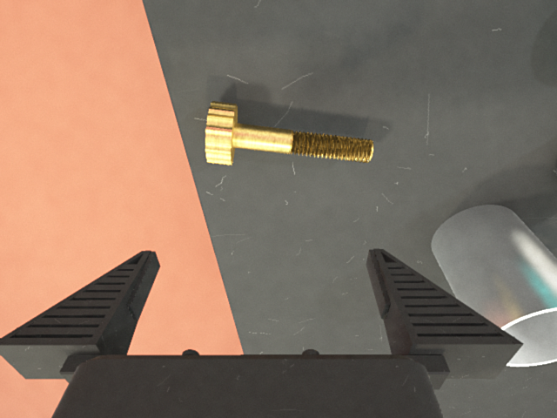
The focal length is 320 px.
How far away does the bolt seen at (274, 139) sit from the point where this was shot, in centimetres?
19.9 cm
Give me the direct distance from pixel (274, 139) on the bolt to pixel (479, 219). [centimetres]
17.8 cm
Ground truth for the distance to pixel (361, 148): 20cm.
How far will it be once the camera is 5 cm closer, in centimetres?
15 cm
